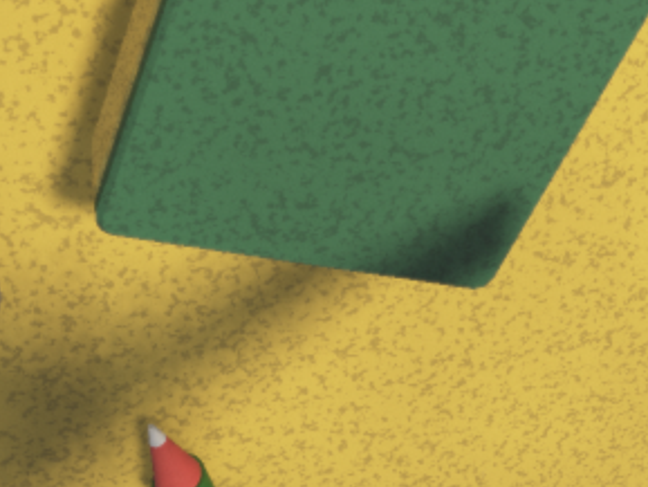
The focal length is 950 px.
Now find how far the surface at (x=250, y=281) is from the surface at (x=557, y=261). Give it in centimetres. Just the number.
7
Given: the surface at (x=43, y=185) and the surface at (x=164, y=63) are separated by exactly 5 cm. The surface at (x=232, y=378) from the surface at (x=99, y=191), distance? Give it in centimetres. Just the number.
7.9
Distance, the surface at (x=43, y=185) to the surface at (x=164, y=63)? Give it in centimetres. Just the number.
5
